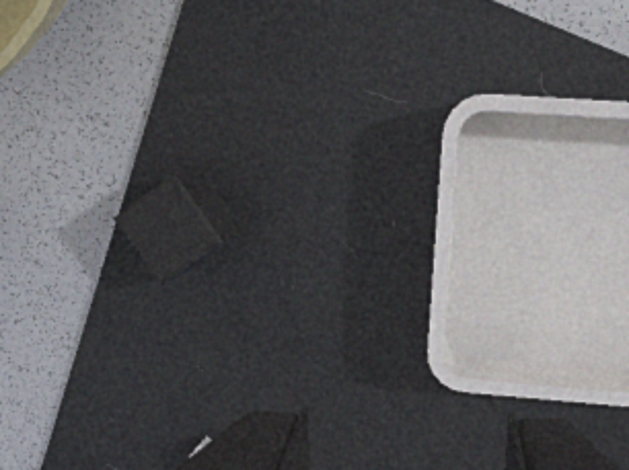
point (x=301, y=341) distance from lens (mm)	248
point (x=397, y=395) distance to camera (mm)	244
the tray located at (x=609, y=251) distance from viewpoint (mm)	219
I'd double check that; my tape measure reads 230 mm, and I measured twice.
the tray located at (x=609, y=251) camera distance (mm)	230
